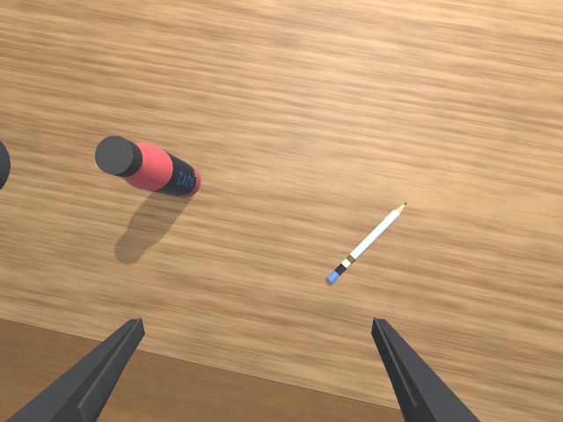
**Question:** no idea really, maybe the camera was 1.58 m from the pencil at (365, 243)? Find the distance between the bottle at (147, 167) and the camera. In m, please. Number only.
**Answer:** 0.23

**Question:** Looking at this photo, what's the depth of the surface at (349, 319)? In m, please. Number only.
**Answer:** 0.32

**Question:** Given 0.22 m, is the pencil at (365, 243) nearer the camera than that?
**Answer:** nope

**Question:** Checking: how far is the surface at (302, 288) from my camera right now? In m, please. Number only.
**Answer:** 0.33

